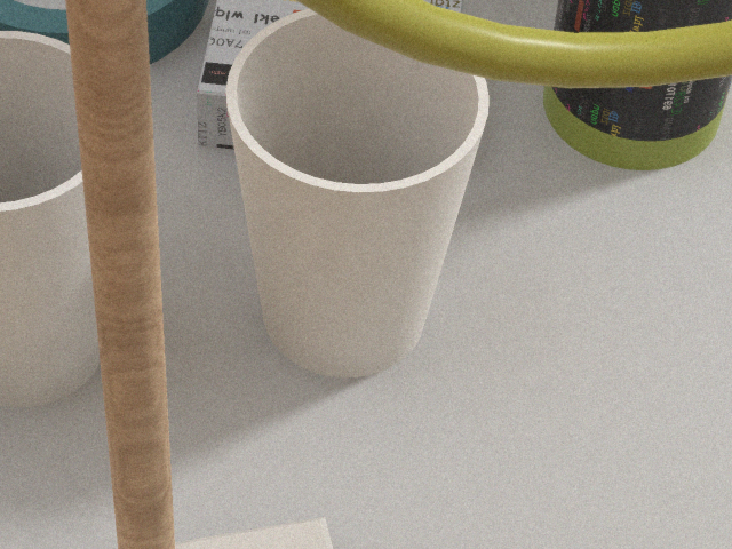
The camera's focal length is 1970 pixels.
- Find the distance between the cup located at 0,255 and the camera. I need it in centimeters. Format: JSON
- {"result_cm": 53.8}
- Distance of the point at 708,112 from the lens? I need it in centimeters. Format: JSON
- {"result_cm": 67.2}
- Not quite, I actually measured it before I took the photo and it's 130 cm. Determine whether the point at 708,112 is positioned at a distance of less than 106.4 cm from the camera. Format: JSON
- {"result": false}
